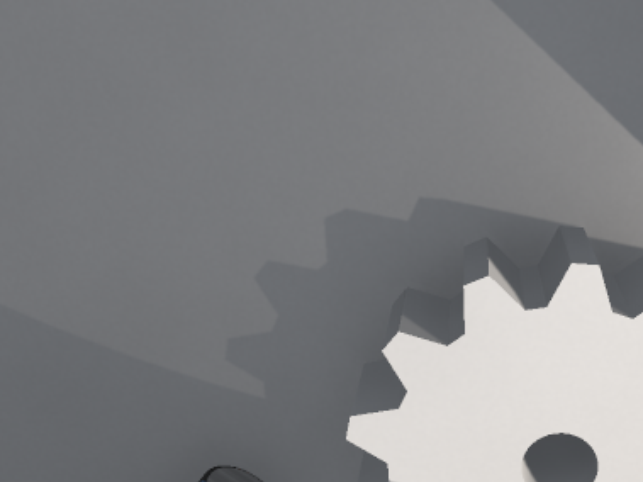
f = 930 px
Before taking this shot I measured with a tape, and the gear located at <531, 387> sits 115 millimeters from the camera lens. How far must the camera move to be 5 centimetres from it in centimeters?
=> 6.5 centimetres
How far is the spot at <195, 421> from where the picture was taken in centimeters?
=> 14.3 centimetres
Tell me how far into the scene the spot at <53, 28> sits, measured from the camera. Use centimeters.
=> 12.8 centimetres
